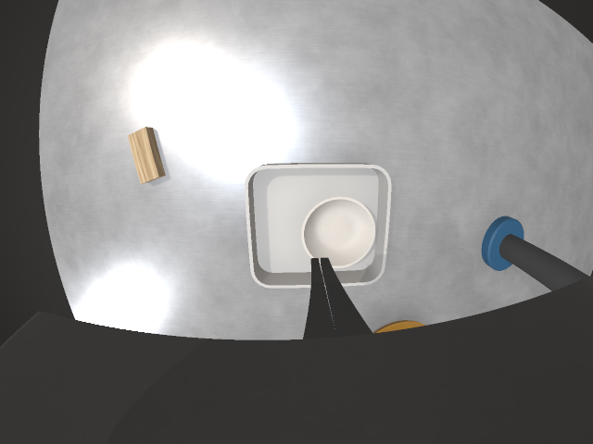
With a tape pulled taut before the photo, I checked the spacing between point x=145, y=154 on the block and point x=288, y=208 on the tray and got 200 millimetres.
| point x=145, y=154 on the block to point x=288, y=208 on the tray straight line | 200 millimetres |
